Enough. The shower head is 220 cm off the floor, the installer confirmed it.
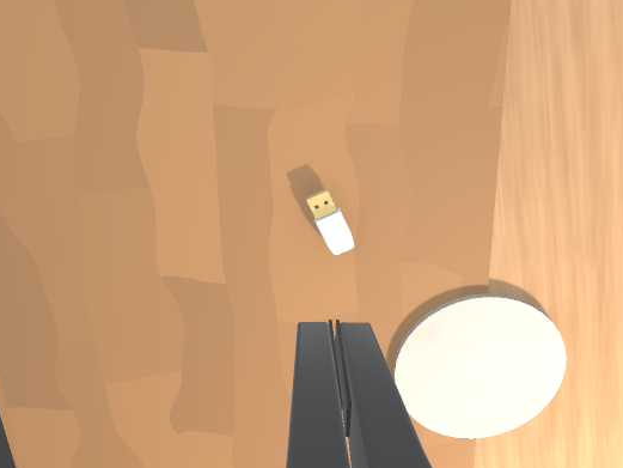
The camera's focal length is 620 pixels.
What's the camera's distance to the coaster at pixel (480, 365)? 36.6 cm
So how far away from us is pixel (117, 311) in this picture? 34.8 cm
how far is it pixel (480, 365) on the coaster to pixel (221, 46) 23 cm
